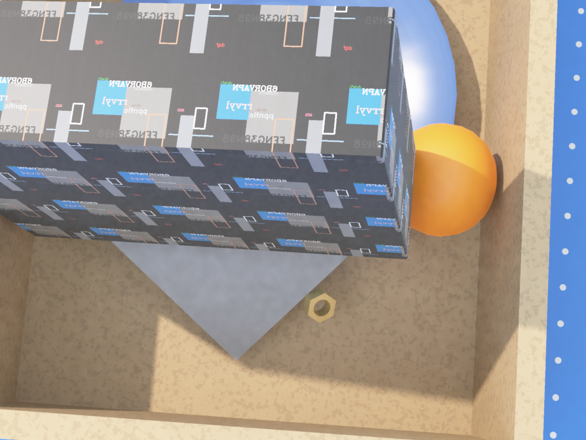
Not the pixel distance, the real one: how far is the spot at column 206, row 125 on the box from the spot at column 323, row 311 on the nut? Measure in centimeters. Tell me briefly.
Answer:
Around 22.3 centimeters, point to point.
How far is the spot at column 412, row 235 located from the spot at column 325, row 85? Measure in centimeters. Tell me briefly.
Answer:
Close to 24.8 centimeters.
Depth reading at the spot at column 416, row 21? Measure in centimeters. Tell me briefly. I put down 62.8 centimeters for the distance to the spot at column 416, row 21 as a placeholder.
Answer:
It's about 62.6 centimeters away.
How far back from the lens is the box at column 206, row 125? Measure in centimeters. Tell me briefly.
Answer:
I'd say 39.6 centimeters.
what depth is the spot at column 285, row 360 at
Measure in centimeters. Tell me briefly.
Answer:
Depth: 61.2 centimeters.
